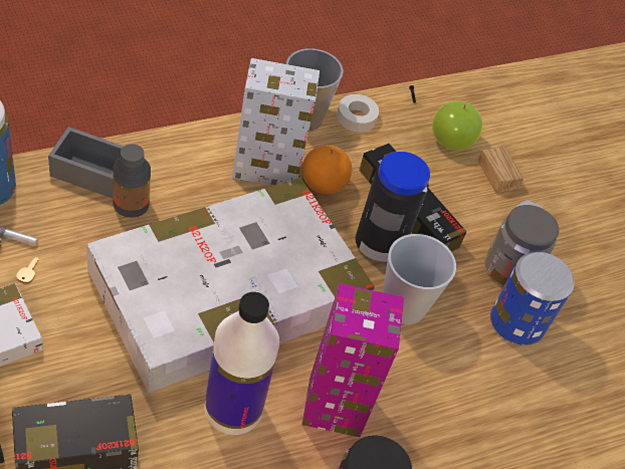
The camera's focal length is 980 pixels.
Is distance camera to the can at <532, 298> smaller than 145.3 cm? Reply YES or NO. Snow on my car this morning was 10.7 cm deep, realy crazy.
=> YES
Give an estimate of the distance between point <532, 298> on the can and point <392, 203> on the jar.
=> 20.5 cm
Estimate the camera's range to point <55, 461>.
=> 100.7 cm
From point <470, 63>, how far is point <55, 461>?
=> 200.7 cm
